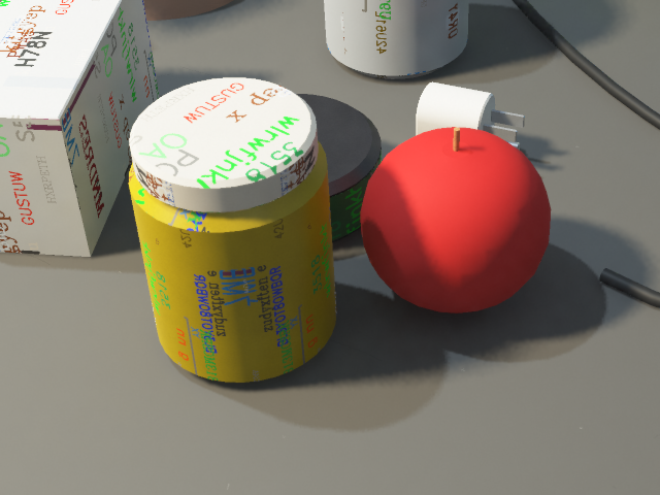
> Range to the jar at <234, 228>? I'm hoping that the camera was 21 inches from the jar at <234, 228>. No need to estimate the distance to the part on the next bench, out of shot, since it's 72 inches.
Around 18 inches
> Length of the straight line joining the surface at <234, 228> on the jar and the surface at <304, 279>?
Around 2 inches
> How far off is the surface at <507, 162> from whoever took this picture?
Around 20 inches
